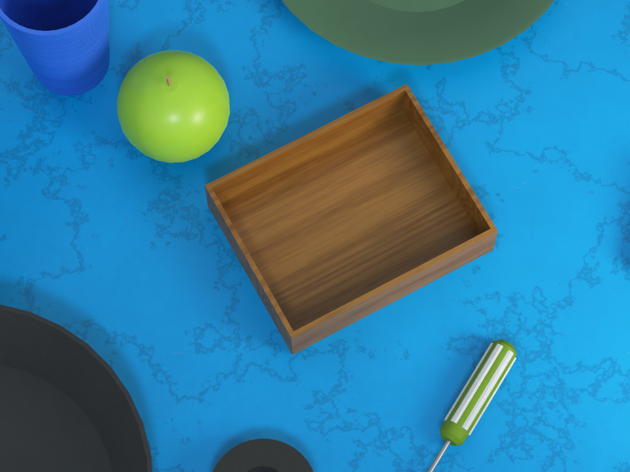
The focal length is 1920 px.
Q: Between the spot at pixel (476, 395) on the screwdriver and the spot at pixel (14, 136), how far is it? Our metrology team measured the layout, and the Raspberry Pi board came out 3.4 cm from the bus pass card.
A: 35.3 cm
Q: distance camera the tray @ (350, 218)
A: 125.6 cm
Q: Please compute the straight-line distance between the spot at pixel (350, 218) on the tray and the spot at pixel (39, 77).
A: 22.7 cm
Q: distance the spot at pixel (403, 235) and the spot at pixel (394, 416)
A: 12.1 cm
